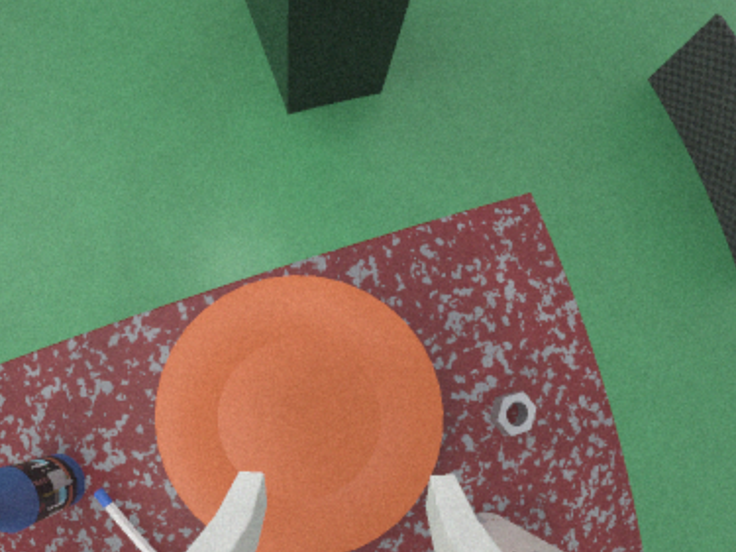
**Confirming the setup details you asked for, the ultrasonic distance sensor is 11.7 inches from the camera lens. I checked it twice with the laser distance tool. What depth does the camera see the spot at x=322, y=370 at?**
13.4 inches

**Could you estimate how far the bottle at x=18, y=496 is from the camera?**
7.8 inches

